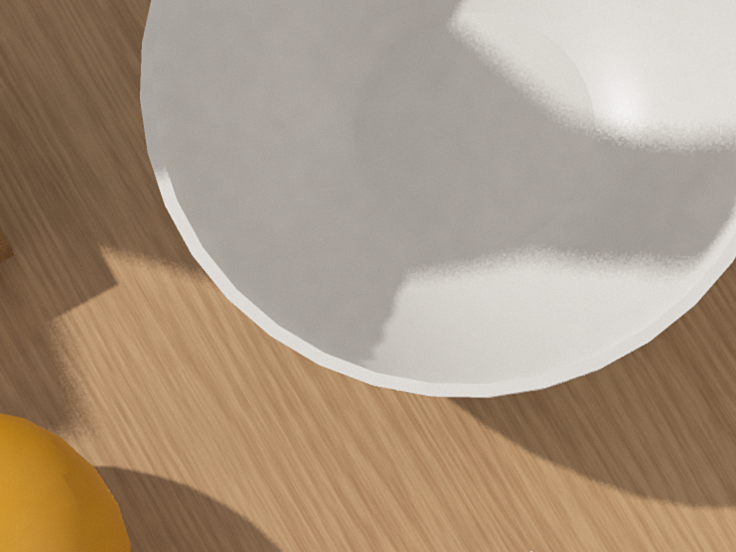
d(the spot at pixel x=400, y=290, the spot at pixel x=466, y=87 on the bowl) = 5.5 cm
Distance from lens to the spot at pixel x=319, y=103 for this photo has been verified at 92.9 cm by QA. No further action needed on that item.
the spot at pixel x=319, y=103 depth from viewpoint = 92.9 cm
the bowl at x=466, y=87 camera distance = 93 cm
